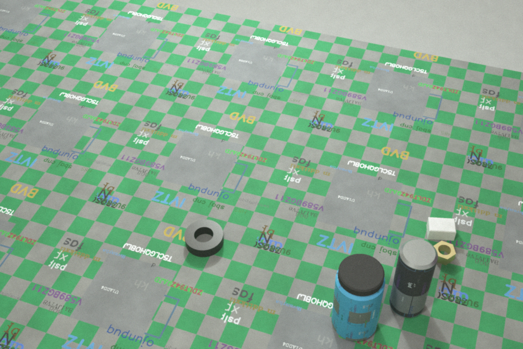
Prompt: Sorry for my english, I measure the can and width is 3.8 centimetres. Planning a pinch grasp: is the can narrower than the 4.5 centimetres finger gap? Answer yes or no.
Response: yes

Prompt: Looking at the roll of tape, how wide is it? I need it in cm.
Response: 4.7

